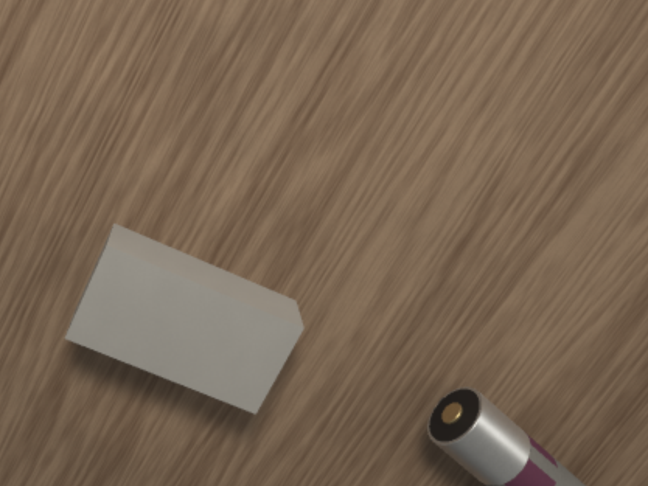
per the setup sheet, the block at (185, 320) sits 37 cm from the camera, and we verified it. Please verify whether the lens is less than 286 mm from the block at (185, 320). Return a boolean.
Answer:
false
